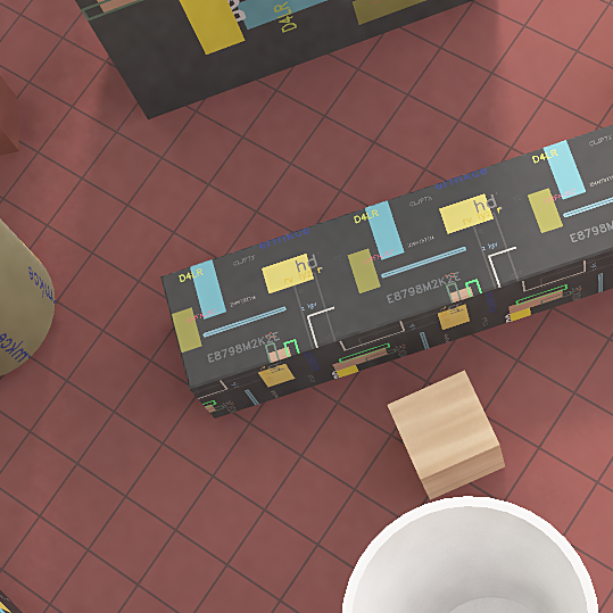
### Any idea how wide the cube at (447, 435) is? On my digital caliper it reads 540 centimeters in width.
I think there's been a mix-up: it looks like 3 centimeters, not 540 centimeters.

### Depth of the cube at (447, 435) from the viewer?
51.9 centimeters.

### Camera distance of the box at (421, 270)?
53.3 centimeters.

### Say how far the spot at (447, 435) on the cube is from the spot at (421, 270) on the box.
6.2 centimeters.

